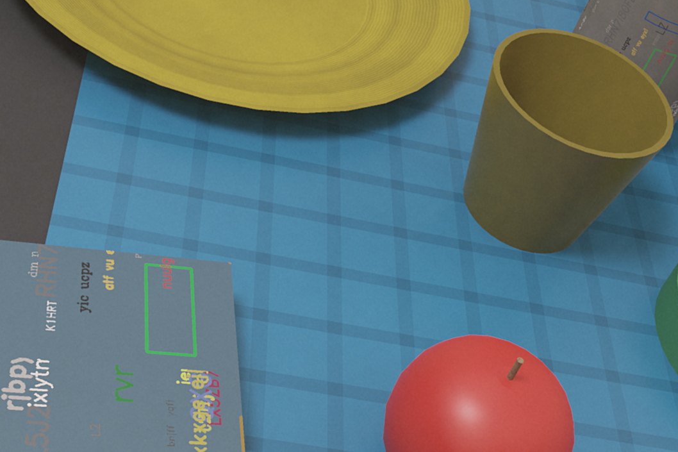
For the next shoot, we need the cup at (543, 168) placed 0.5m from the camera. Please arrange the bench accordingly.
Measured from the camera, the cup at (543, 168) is 0.56m away.
